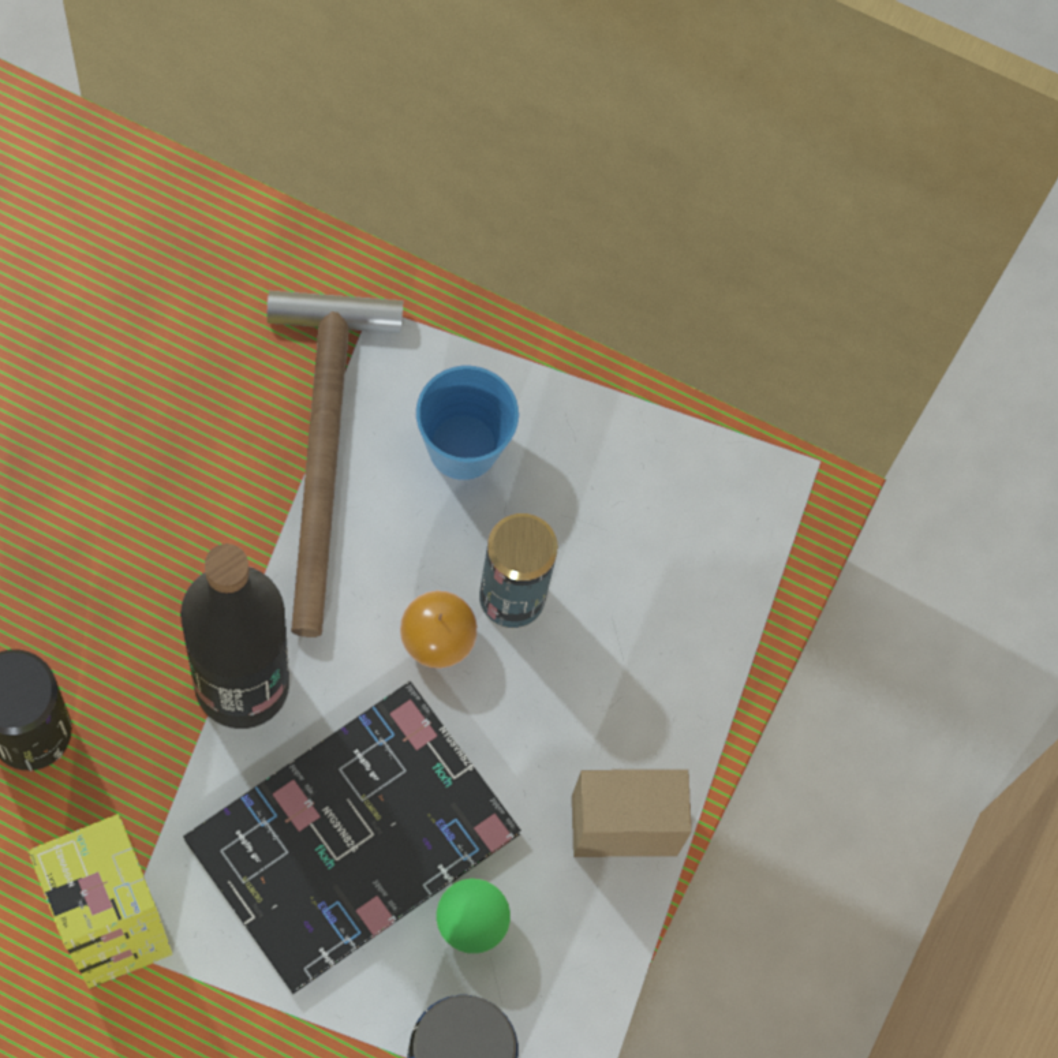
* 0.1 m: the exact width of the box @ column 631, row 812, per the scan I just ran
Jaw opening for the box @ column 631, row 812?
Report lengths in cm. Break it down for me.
Physical size ~ 10.0 cm (as stated)
No estimate is needed, so the answer is 10.0 cm.
